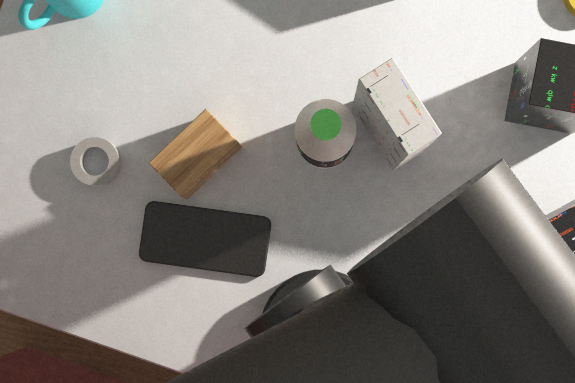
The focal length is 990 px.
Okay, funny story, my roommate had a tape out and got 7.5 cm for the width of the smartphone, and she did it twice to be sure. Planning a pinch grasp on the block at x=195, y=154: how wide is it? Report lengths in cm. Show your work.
Depth ≈ 107.4 cm
Edges: (177, 135), (214, 174)
Size in the image = √((214 - 177)² + (174 - 135)²) = 54 px
Physical size = depth · size in the image / focal length = 107.4 · 54 / 990 = 5.9 cm
